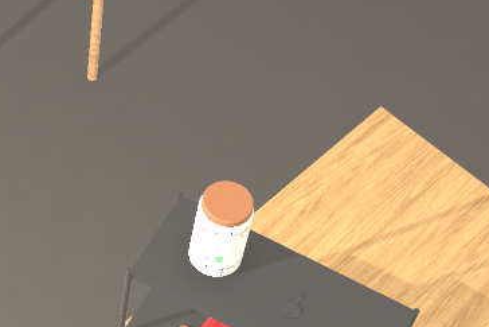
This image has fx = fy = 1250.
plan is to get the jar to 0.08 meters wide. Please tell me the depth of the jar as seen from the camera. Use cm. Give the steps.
Physical span: about 8.3 cm
Edges: (196, 223), (248, 234)
Apparent span = sqrt((248 - 196)^2 + (234 - 223)^2) = 53 px
Distance = focal length * physical span / apparent span = 1250 * 8.3 / 53 = 195.8 cm
